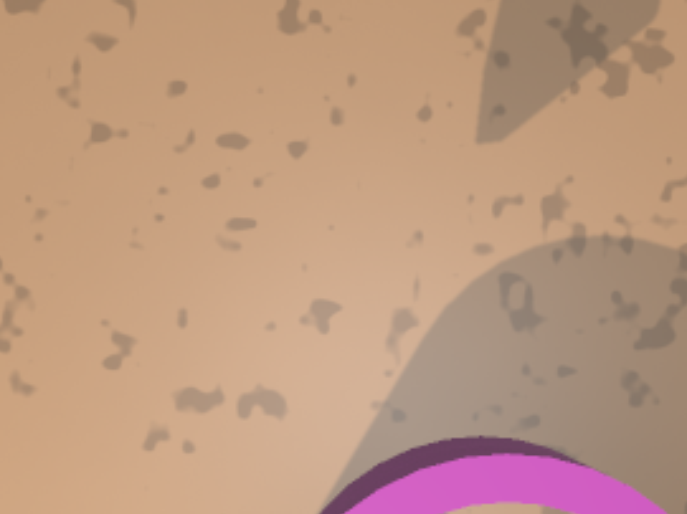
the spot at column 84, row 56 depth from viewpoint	25.5 cm
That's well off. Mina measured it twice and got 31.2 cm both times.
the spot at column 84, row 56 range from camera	31.2 cm
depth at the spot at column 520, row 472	24 cm
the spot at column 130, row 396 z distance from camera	30.3 cm
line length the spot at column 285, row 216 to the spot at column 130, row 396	6.4 cm
